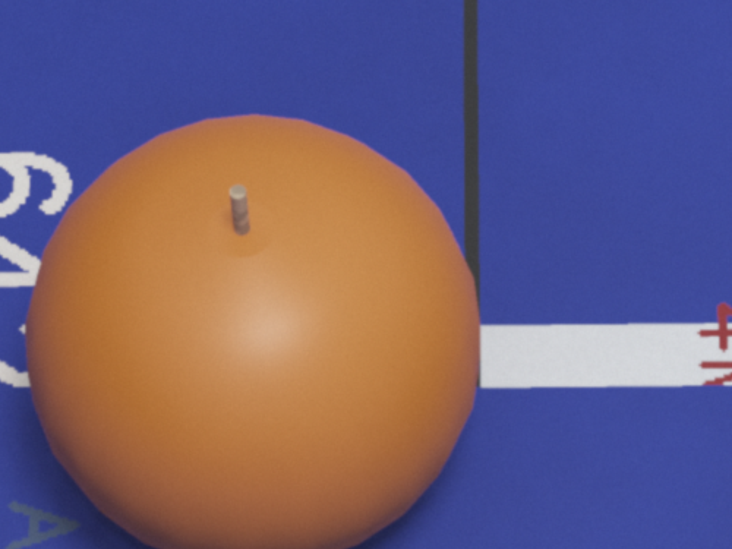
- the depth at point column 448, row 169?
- 668 mm
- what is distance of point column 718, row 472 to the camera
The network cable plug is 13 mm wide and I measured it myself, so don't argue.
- 635 mm
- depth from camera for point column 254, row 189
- 589 mm
